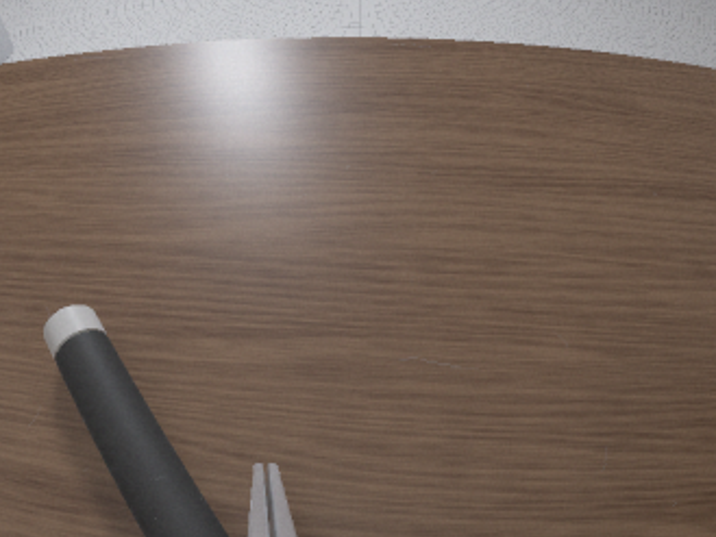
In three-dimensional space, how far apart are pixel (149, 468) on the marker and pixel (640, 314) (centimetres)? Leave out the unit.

15.1

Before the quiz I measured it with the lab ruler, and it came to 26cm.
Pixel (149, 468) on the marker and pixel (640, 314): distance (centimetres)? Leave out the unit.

26

